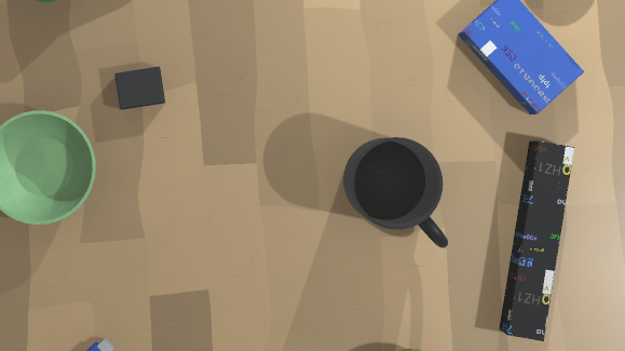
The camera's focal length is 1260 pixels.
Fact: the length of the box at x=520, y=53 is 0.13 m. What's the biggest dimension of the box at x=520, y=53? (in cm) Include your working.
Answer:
Actual span = 13.0 cm (as stated)
Answer: 13.0 cm
